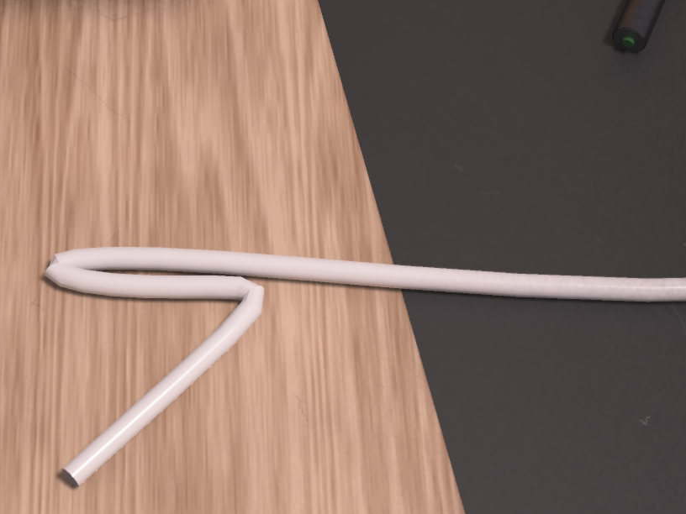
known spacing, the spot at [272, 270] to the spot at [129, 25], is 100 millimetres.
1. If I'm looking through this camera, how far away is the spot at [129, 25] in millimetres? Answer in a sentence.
That's 506 millimetres.
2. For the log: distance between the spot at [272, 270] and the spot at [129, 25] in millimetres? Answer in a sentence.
It comes to 100 millimetres.
